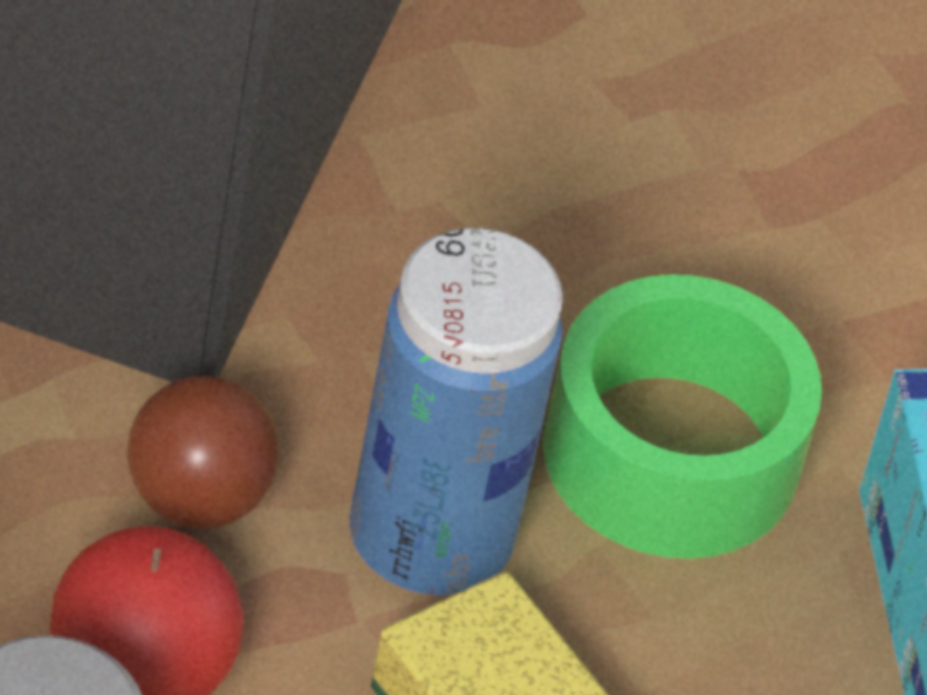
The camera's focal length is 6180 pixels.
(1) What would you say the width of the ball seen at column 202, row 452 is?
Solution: 0.06m
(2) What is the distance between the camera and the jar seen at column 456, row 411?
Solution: 2.21m
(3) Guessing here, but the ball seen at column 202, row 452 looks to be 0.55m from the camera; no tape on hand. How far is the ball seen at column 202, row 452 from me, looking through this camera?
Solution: 2.27m
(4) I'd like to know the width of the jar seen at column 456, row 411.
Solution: 0.06m
